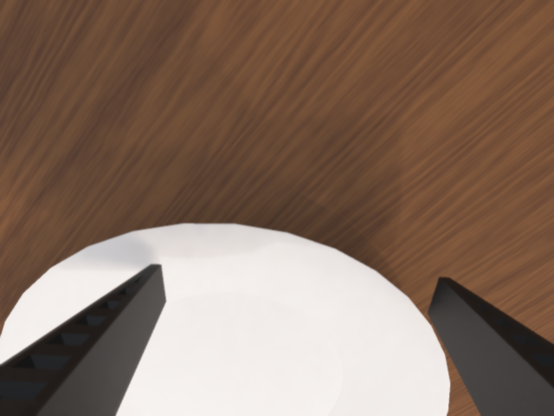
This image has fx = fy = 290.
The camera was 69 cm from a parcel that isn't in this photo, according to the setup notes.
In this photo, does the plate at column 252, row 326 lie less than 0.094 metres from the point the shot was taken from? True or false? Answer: false
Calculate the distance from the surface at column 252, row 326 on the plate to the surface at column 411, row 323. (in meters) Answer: around 0.073 metres
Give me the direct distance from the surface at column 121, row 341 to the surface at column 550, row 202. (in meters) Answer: around 0.168 metres
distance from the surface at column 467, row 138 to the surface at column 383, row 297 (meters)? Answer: around 0.07 metres
